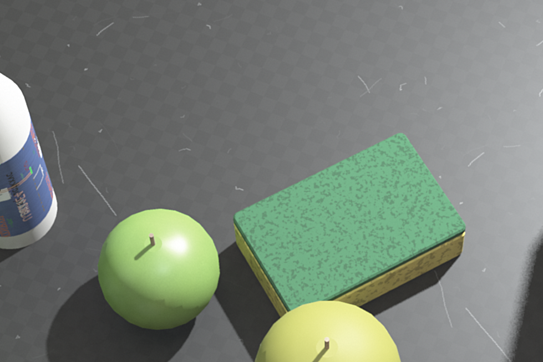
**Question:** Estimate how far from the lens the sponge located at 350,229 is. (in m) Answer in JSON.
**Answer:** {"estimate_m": 0.938}

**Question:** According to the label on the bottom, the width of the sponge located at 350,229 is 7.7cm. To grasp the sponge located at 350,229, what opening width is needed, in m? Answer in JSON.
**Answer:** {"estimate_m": 0.077}

